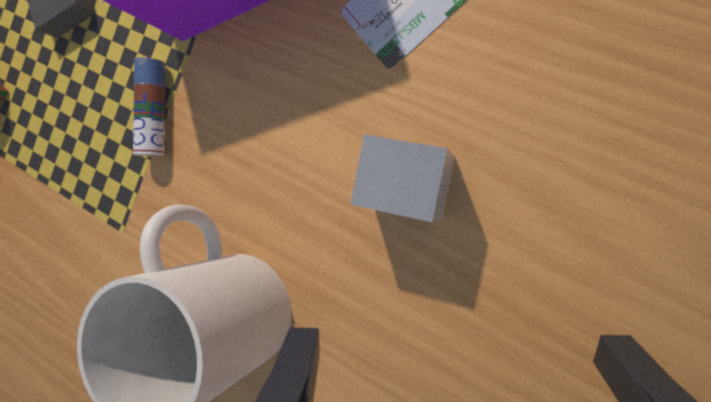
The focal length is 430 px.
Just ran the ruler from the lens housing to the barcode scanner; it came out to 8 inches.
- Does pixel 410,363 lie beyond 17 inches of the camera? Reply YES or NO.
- NO
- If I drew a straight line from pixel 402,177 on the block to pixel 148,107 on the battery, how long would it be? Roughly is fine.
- 8 inches
